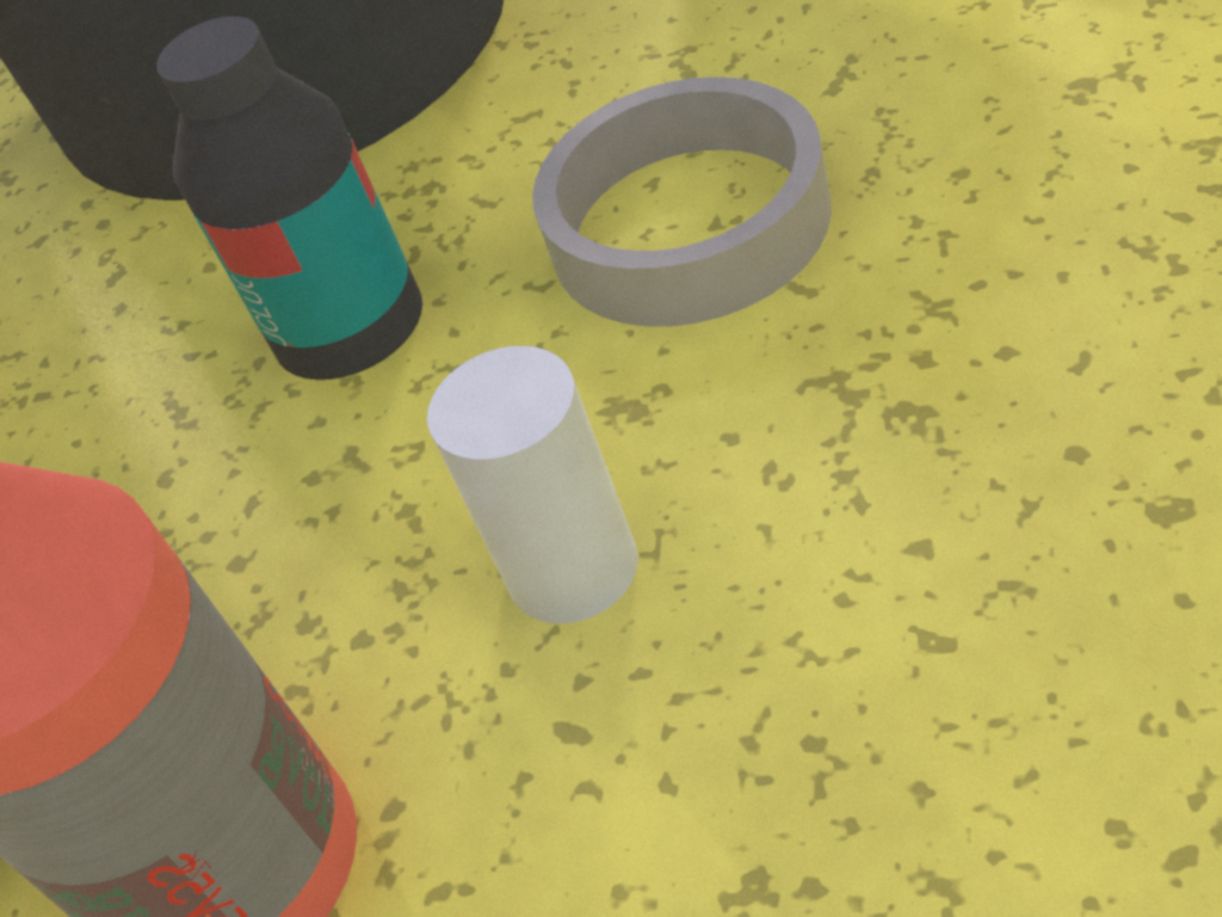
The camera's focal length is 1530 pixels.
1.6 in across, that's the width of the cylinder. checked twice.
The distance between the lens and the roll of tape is 20.5 in.
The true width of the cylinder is 1.6 in.
